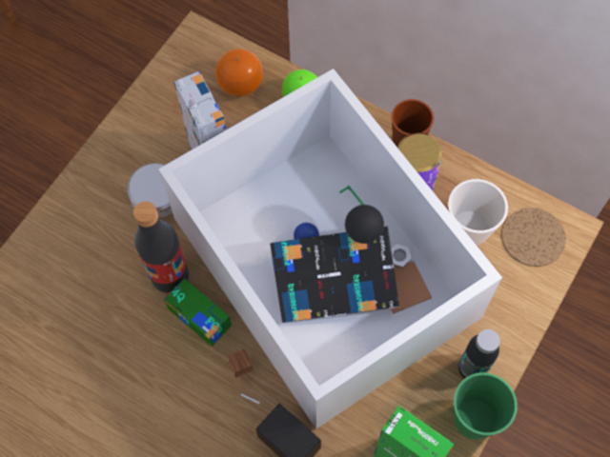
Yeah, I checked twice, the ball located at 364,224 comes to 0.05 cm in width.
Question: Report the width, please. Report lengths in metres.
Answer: 0.05 cm can't be right. It looks like about 0.05 m.

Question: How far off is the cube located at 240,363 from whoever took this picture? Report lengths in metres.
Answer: 1.37 m

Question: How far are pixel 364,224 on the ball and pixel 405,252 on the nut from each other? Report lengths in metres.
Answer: 0.13 m

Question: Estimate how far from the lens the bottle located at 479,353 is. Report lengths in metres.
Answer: 1.28 m

